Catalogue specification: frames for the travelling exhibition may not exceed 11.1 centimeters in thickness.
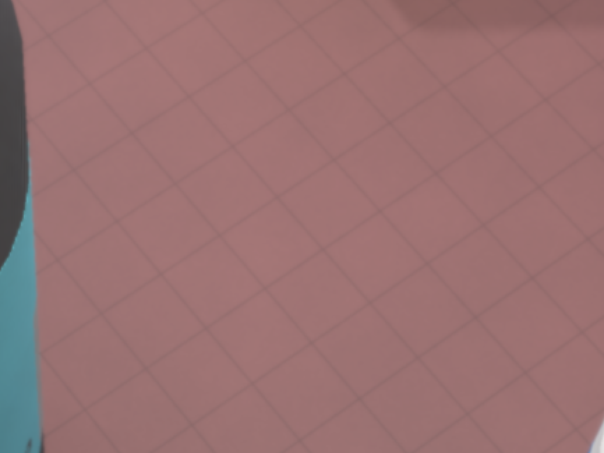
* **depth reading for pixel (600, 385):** 40.2 centimeters
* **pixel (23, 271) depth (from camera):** 28.8 centimeters
